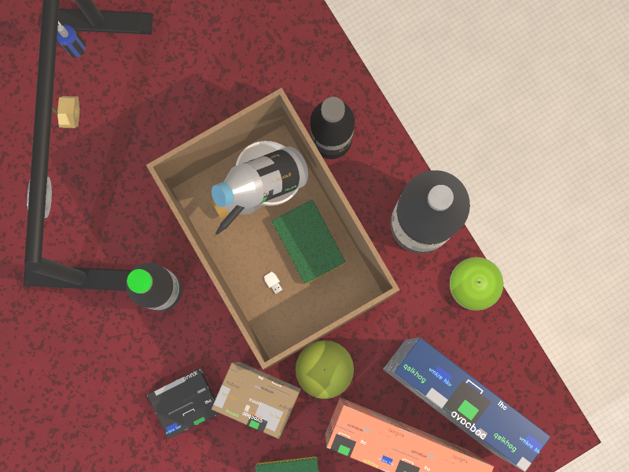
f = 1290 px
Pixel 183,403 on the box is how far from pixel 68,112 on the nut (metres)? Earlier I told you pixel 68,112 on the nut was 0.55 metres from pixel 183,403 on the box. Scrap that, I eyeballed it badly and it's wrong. Estimated: 0.45 metres.
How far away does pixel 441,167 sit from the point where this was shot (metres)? Depth: 2.6 metres.
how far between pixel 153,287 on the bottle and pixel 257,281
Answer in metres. That's roughly 0.23 metres.
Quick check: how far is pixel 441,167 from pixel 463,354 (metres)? 0.82 metres or so.
